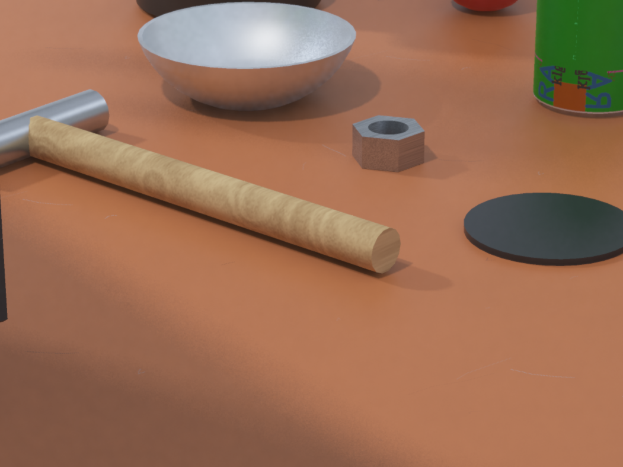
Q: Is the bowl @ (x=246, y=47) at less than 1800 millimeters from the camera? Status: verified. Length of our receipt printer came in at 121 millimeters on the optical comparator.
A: Yep
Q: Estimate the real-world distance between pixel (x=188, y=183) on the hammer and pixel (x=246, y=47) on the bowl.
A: ~261 millimeters
